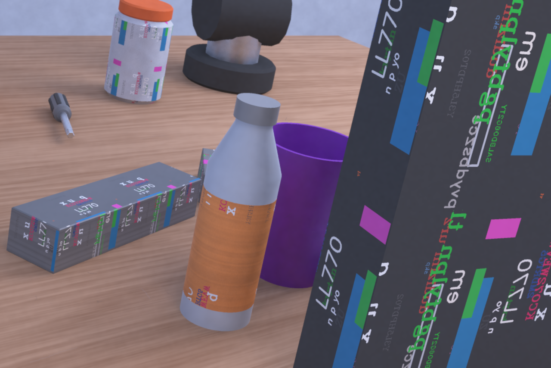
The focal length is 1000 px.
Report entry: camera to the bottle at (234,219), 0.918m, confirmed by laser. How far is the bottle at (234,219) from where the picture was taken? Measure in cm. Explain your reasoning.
Distance from the camera ≈ 91.8 cm (from the question)
No estimate is needed, so the answer is 91.8 cm.
